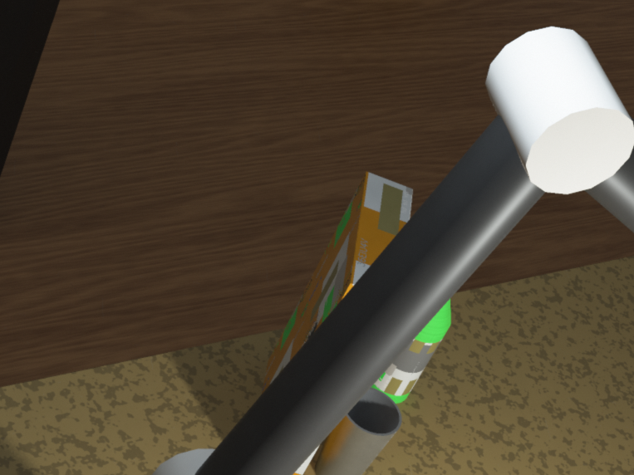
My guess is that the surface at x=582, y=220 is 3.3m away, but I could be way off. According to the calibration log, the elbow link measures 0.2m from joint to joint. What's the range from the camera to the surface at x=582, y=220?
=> 3.7m
